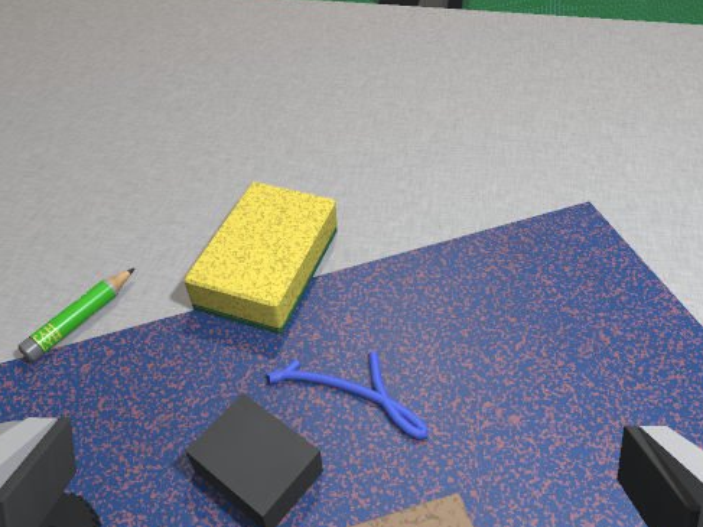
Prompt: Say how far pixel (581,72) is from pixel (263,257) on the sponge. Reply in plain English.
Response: Roughly 41.1 cm in a straight line.

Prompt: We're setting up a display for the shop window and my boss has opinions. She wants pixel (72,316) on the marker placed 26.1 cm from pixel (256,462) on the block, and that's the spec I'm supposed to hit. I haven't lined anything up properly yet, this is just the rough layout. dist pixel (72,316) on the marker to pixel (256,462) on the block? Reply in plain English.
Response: approx 18.2 cm

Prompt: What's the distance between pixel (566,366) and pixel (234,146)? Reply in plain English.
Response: My estimate is 35 cm.

